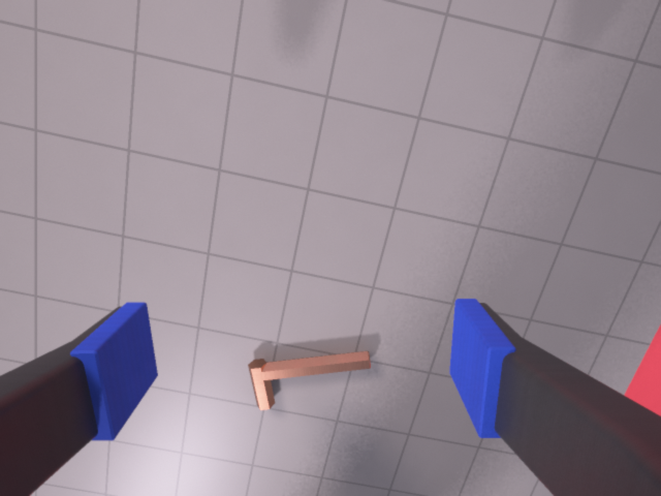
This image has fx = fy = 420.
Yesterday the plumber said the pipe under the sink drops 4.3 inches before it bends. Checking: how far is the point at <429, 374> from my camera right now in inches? The camera is 8.3 inches from the point at <429, 374>.
